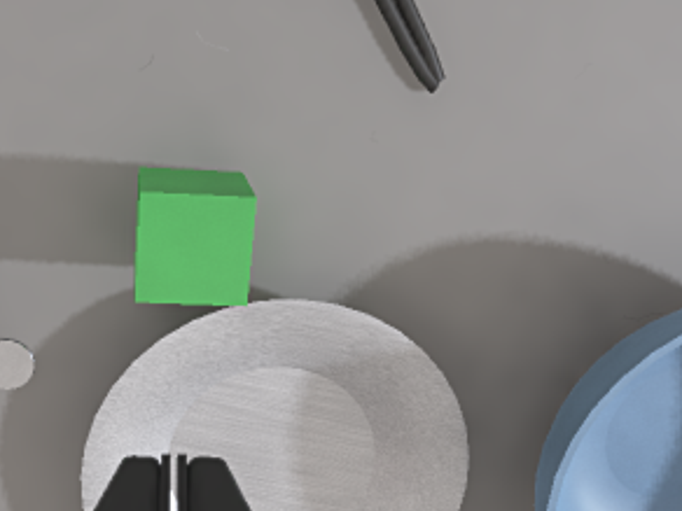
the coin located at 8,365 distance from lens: 303 mm
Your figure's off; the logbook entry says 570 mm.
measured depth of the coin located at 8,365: 570 mm
